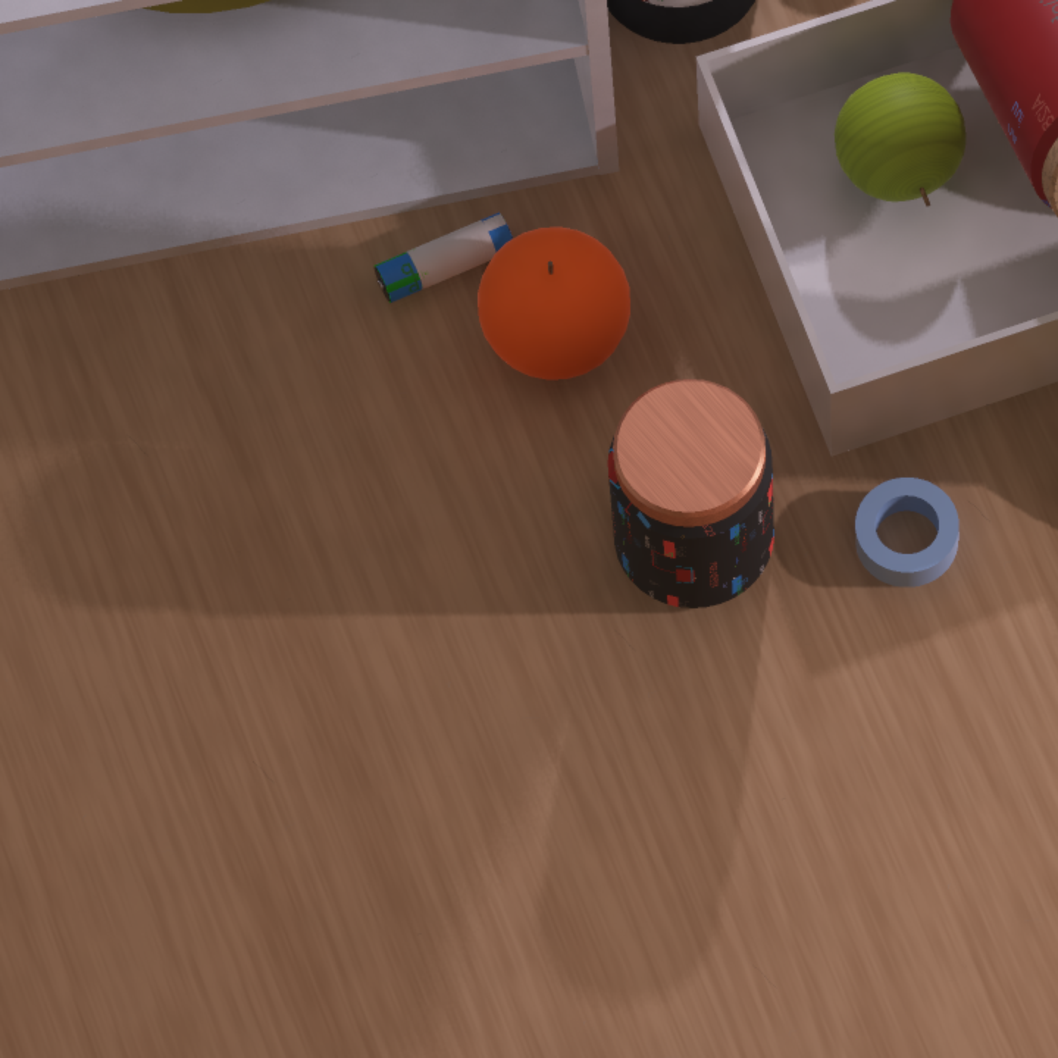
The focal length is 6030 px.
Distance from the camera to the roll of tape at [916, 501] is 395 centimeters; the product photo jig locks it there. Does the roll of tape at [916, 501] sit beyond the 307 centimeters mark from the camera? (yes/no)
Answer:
yes
